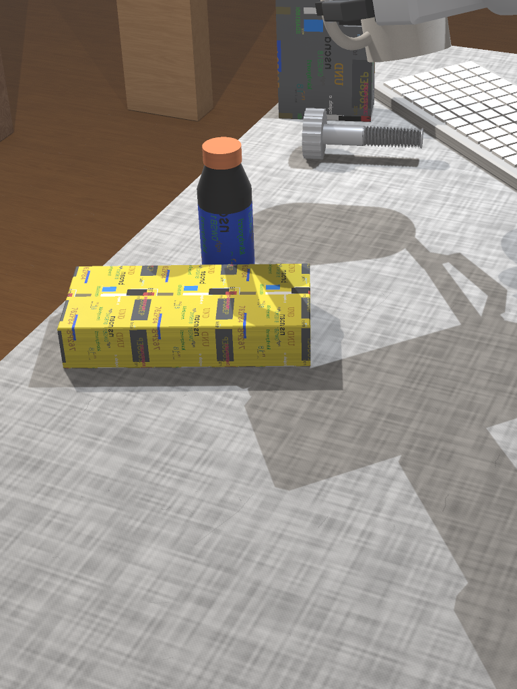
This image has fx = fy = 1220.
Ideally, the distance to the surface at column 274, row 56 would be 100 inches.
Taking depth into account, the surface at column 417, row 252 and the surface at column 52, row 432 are 14.1 inches apart.
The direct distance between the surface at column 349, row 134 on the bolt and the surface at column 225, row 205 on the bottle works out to 10.1 inches.
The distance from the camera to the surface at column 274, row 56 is 125.5 inches.
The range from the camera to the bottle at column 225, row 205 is 36.7 inches.
